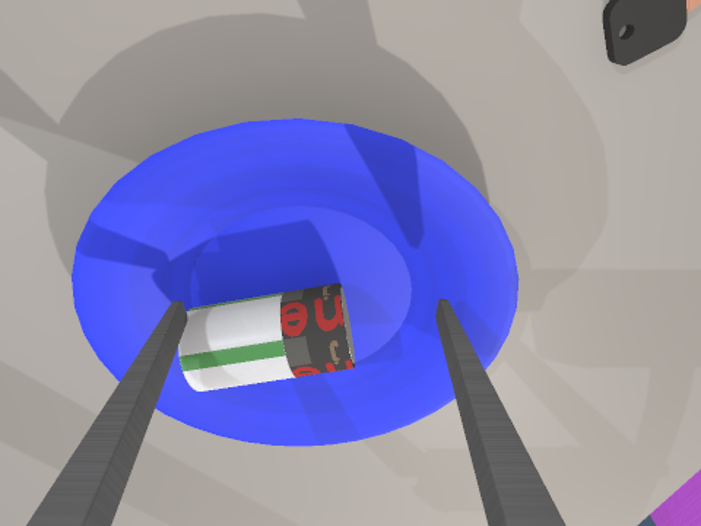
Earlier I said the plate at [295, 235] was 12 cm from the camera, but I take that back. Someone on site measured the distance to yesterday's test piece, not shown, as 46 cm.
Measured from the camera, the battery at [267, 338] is 13.8 cm away.
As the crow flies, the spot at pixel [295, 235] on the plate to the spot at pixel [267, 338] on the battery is 3.9 cm.
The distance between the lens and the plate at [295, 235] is 14.7 cm.
